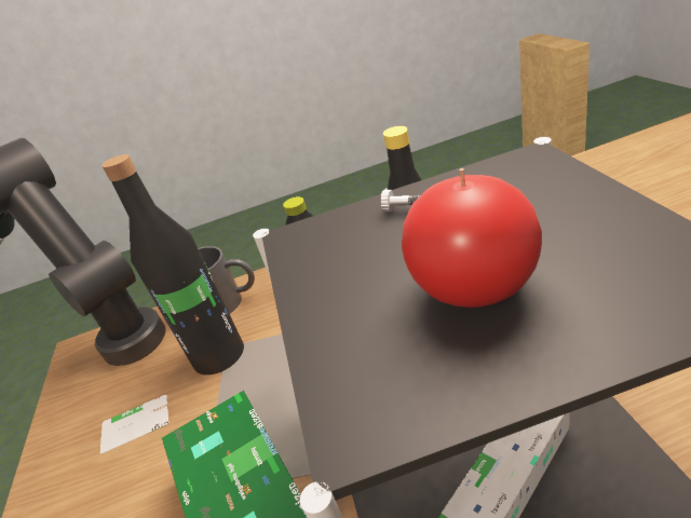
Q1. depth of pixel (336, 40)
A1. around 275 centimetres

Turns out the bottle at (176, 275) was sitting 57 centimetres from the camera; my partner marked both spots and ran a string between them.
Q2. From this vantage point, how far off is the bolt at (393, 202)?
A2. around 41 centimetres

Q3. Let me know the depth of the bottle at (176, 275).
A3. 57 centimetres

